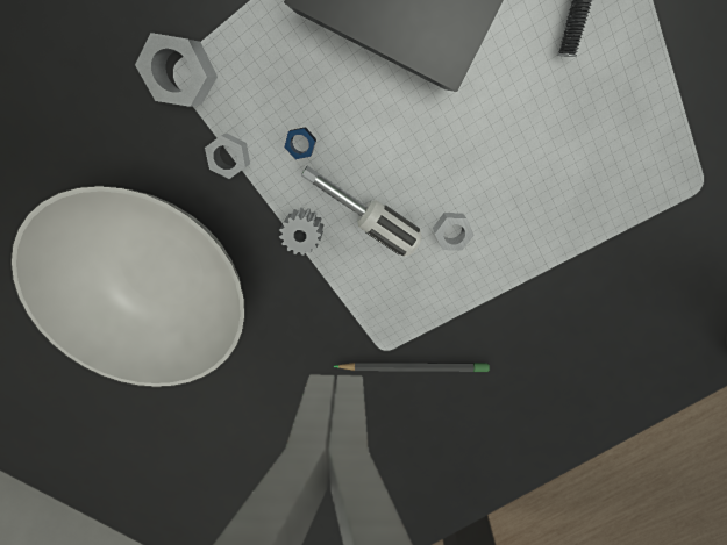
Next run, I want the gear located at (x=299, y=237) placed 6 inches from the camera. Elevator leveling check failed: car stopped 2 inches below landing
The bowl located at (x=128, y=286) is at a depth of 13 inches.
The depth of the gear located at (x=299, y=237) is 12 inches.
